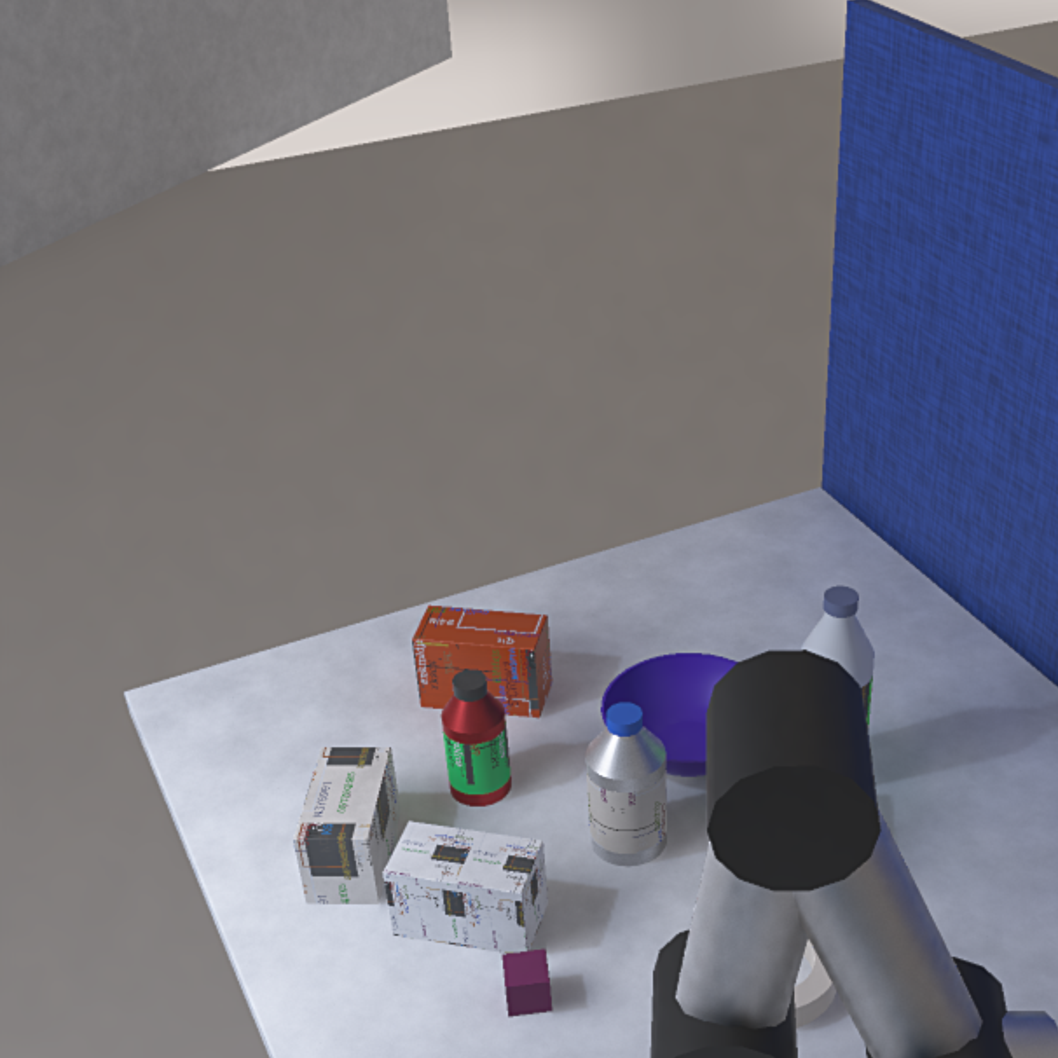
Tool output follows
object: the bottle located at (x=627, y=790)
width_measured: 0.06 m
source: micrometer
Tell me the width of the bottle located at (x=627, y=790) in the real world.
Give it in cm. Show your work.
Real size ≈ 6.0 cm (from the question)
So the width is 6.0 cm.
